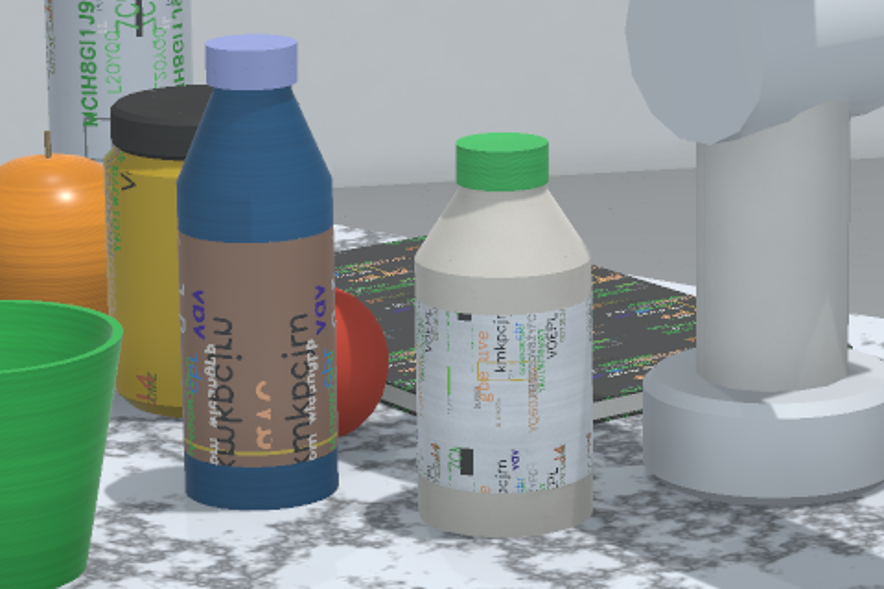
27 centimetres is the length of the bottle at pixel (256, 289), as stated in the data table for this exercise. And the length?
27 centimetres

